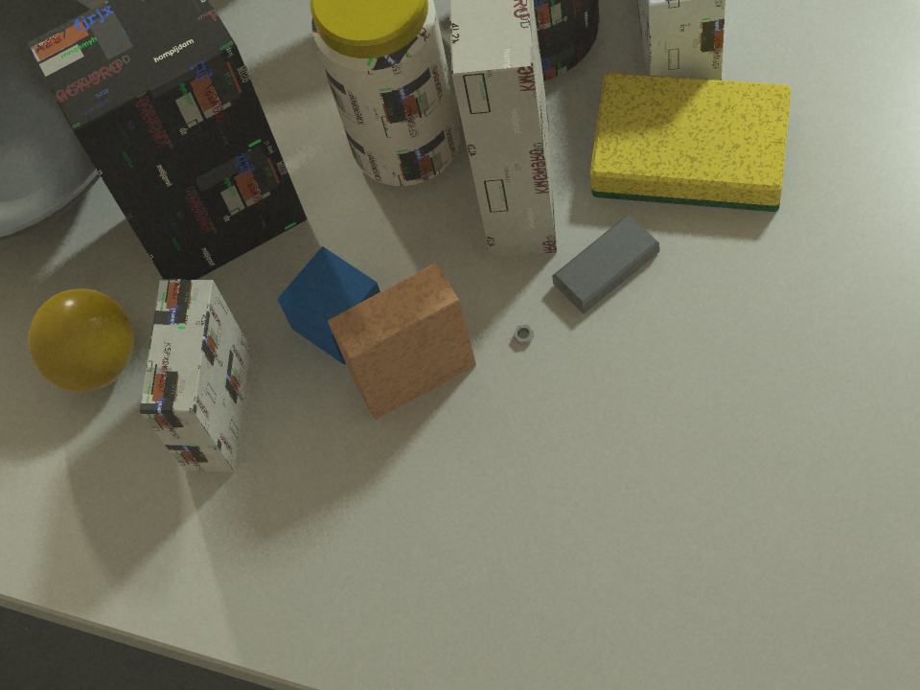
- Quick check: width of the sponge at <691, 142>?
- About 7.2 cm.
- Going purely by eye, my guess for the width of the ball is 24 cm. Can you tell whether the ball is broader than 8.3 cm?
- no
